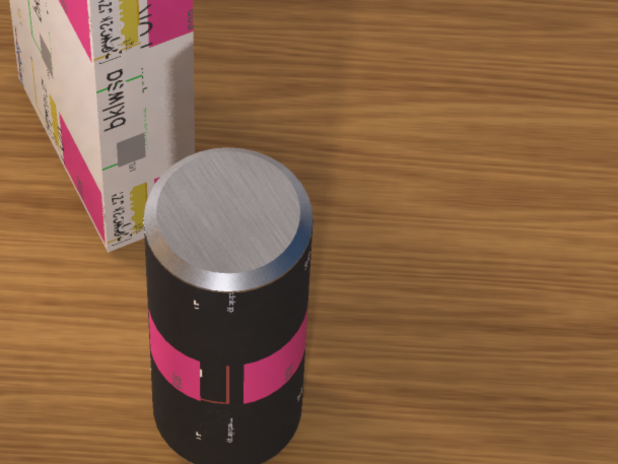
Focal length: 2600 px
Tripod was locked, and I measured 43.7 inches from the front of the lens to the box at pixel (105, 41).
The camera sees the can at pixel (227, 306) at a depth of 41.7 inches.
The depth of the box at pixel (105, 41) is 43.7 inches.
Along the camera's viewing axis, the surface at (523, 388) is 48.2 inches out.
